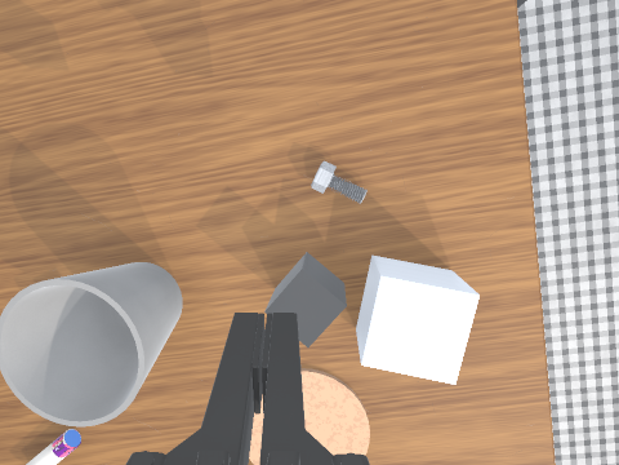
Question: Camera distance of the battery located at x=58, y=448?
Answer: approximately 281 mm

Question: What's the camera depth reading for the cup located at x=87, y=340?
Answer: approximately 247 mm

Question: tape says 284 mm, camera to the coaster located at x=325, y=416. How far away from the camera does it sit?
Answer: 284 mm

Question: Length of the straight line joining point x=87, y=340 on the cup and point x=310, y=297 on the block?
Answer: approximately 148 mm

